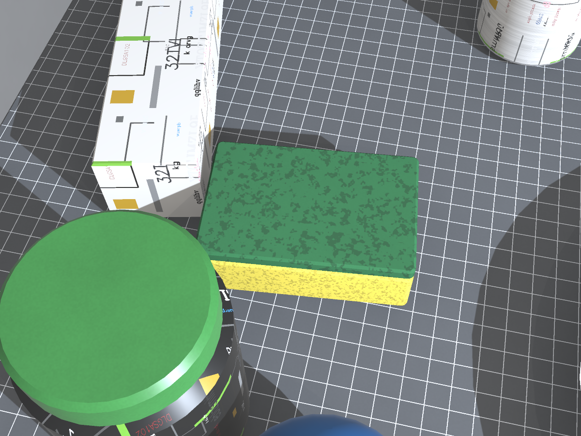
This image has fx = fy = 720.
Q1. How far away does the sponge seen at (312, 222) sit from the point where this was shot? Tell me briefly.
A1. The distance from the camera to the sponge seen at (312, 222) is 28.5 centimetres.

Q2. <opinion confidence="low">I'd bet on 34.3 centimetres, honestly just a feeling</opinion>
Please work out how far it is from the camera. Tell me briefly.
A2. The sponge seen at (312, 222) has a depth from the camera of 28.5 centimetres.

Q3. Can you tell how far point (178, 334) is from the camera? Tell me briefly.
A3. The distance between the lens and point (178, 334) is 18.9 centimetres.

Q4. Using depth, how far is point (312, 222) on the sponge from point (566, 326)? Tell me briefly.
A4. A straight line from point (312, 222) on the sponge to point (566, 326) would be 11.2 centimetres long.

